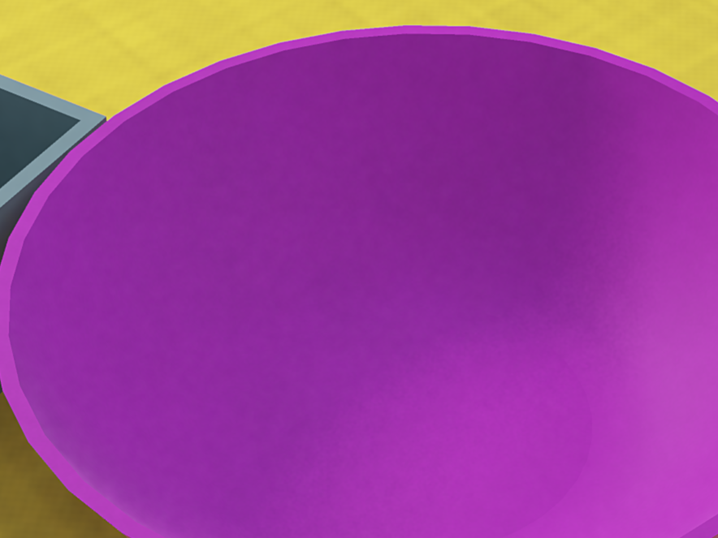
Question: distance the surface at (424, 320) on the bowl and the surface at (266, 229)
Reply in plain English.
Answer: My estimate is 1.5 in.

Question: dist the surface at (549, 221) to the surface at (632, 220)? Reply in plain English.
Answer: Somewhere around 0.7 in.

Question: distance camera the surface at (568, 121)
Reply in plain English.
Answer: Estimated at 16.3 in.

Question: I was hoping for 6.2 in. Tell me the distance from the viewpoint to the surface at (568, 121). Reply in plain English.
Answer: I'd say 16.3 in.

